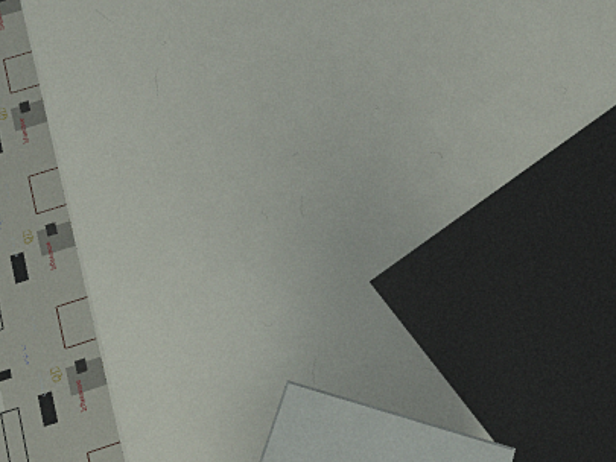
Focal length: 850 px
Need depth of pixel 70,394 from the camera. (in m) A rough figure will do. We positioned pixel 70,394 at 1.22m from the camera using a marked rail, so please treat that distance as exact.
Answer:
1.22
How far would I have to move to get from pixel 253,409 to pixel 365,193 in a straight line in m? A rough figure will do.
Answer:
0.11
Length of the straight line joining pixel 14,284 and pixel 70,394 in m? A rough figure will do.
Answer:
0.19
